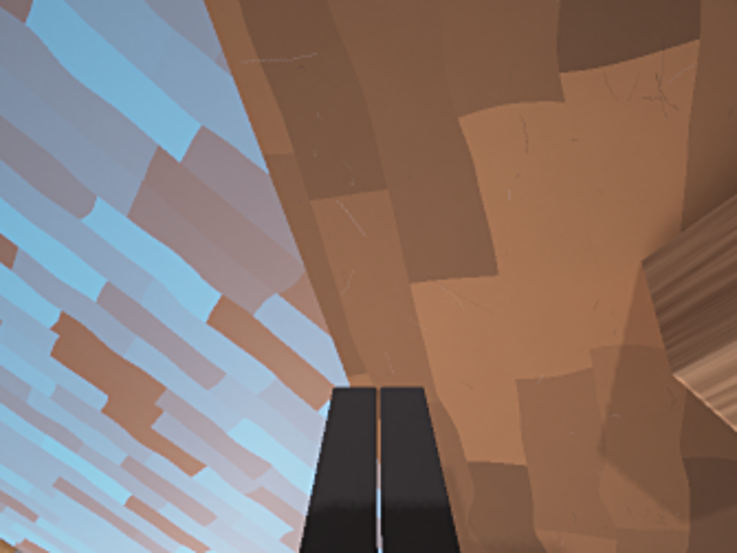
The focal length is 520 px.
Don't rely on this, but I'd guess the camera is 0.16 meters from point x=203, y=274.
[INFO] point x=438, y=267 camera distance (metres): 0.16
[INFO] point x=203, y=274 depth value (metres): 0.19
